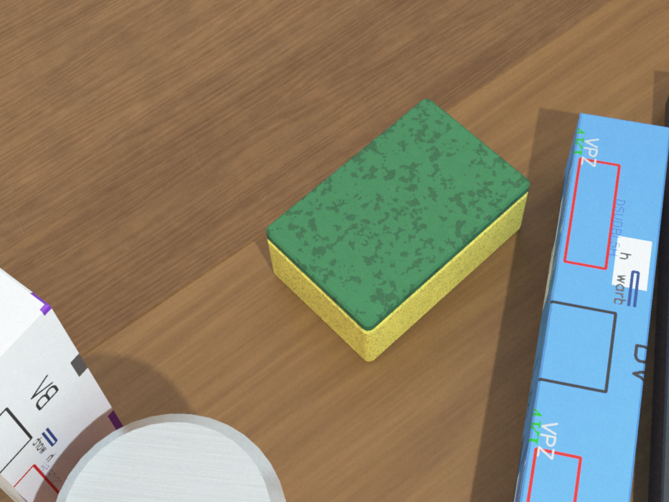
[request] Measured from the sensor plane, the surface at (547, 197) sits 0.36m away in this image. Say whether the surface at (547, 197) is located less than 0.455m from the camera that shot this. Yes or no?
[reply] Yes.
